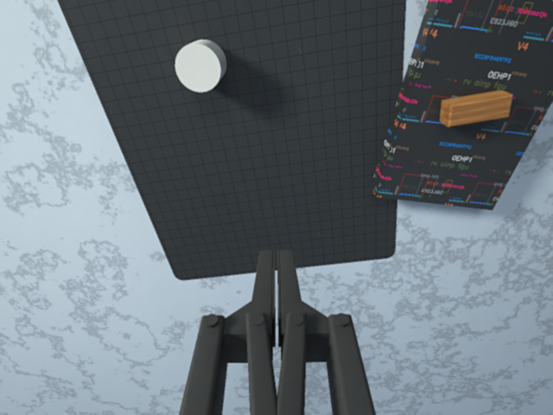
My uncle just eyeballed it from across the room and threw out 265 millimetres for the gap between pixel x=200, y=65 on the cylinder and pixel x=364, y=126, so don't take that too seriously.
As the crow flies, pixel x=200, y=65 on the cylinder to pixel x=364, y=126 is 154 millimetres.
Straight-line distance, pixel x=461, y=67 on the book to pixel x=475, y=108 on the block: 34 millimetres.
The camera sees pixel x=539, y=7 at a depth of 239 millimetres.
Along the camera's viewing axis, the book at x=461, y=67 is 261 millimetres out.
